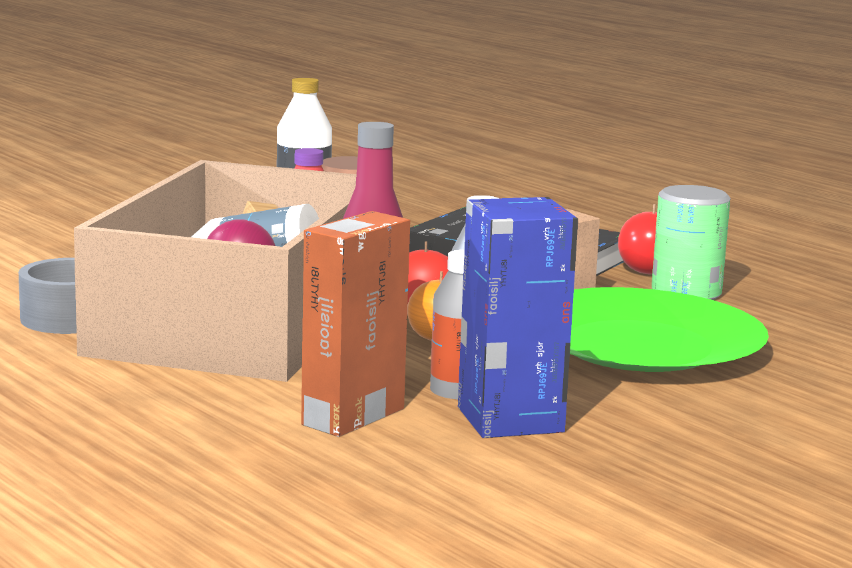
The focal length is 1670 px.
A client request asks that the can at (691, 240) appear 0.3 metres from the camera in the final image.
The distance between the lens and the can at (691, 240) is 1.7 metres.
